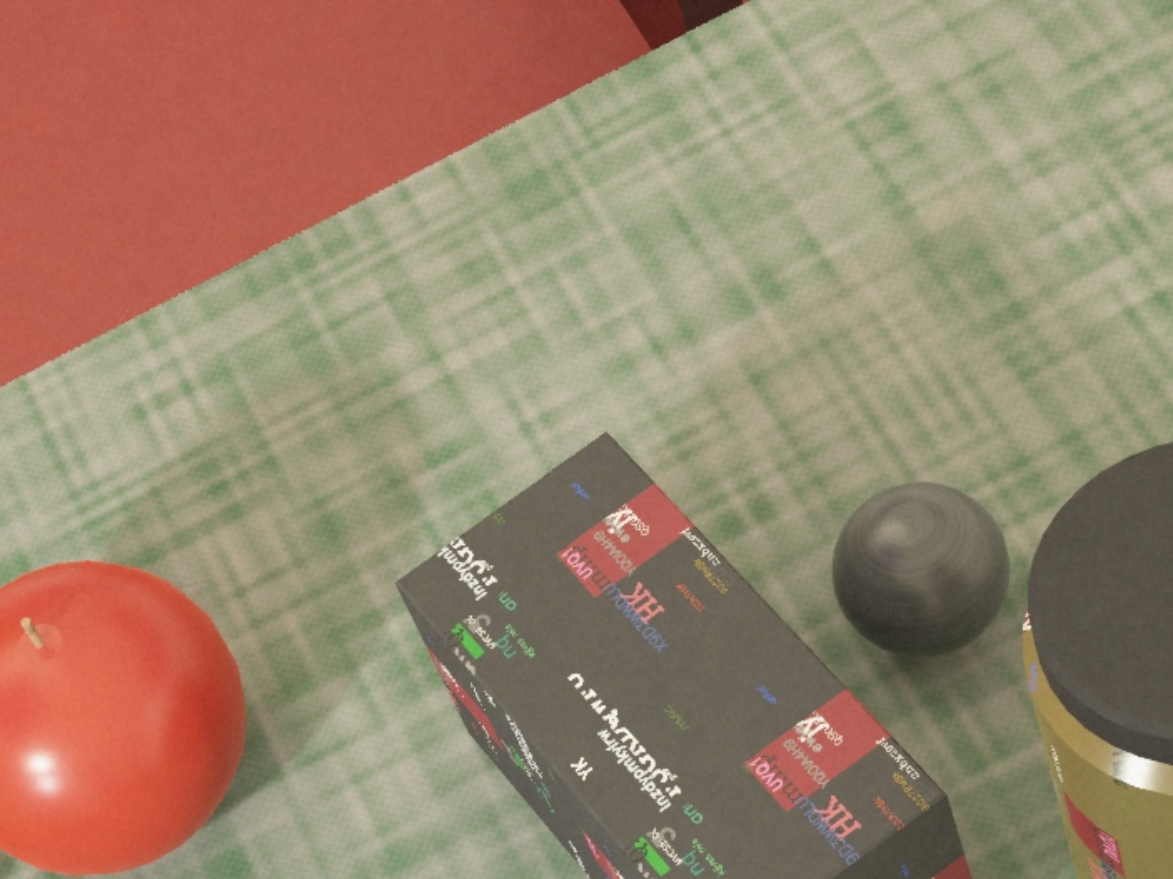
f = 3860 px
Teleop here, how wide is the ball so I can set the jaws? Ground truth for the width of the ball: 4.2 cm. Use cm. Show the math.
Real span = 4.2 cm (as stated)
There's nothing to calculate: the width is 4.2 cm.
